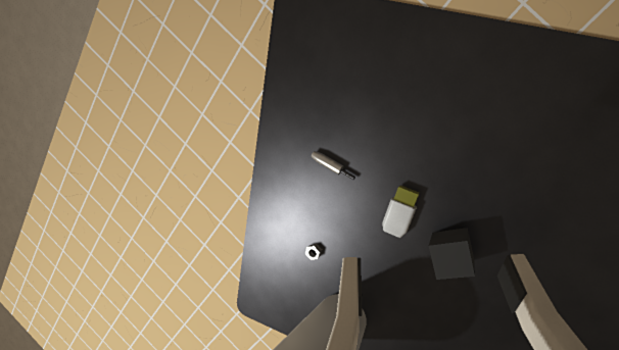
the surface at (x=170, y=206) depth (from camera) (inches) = 15.3
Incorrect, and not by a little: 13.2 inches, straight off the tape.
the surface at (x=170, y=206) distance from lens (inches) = 13.2
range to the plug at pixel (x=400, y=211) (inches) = 8.6
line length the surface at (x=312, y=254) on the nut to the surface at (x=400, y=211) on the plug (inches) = 3.5
